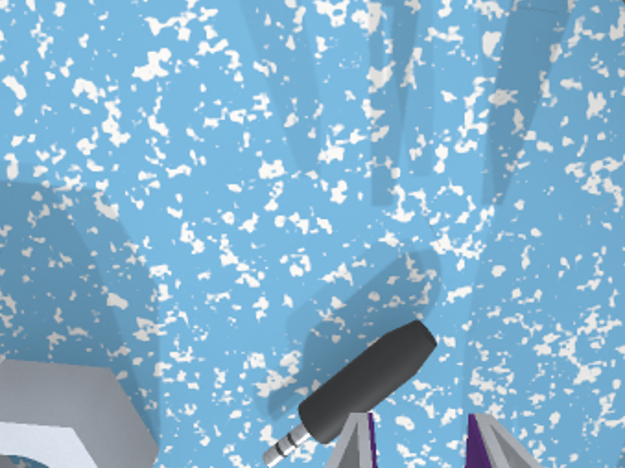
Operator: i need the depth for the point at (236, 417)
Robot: Maybe 0.143 m.
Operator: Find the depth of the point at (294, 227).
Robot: Approximately 0.128 m.
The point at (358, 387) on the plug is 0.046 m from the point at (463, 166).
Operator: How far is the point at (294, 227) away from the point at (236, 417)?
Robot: It comes to 0.043 m.
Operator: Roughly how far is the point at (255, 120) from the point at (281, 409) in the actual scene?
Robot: I get 0.06 m.
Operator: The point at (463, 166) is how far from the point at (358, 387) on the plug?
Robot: I get 0.046 m.
